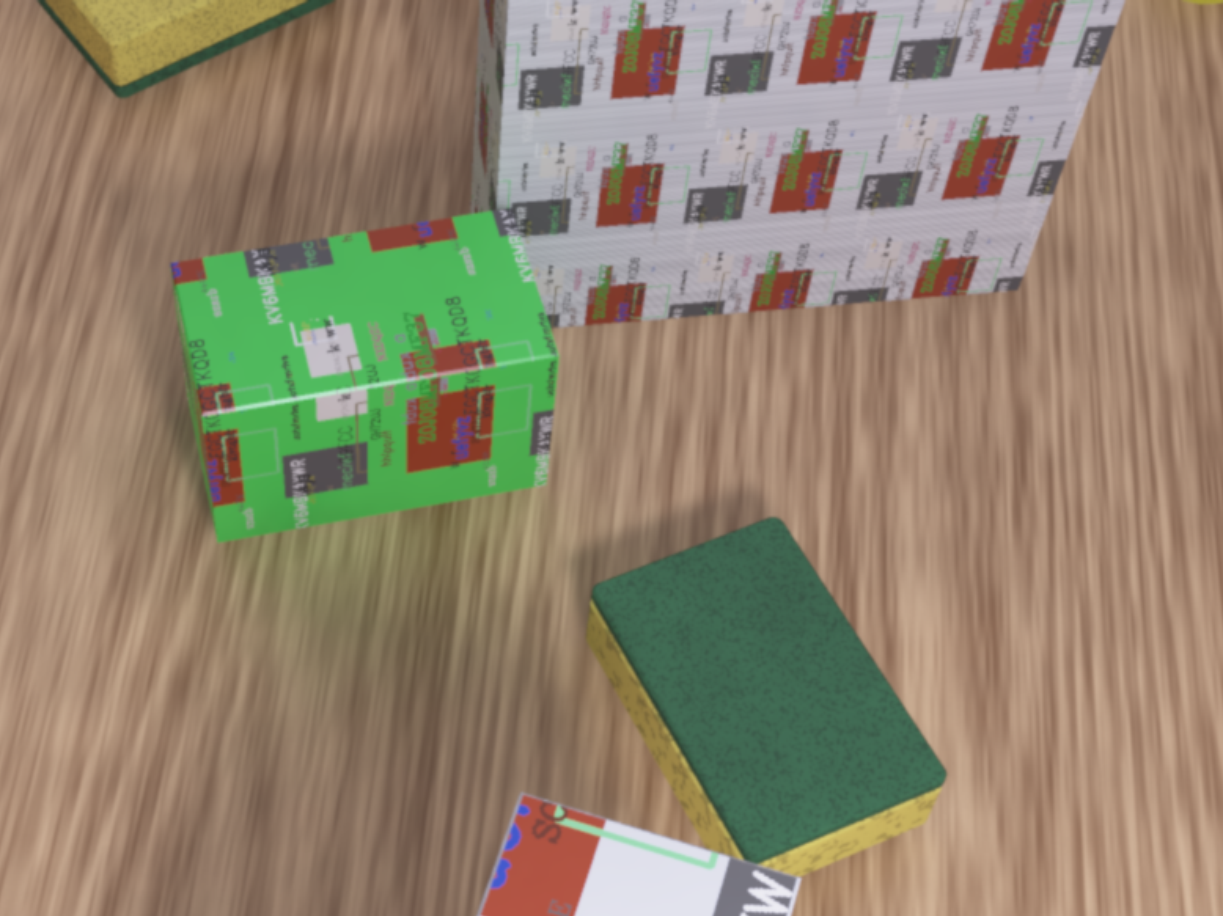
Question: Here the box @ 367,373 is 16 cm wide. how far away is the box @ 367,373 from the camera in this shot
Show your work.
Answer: Actual span ~ 16.0 cm (your figure)
Opposite edges: (188, 403), (554, 339)
Span in pixels = sqrt((554 - 188)**2 + (403 - 339)**2) = 372 px
Focal length ~ 2200 px
Distance = focal length * actual span / span in pixels = 2200 * 16.0 / 372 = 94.6 cm
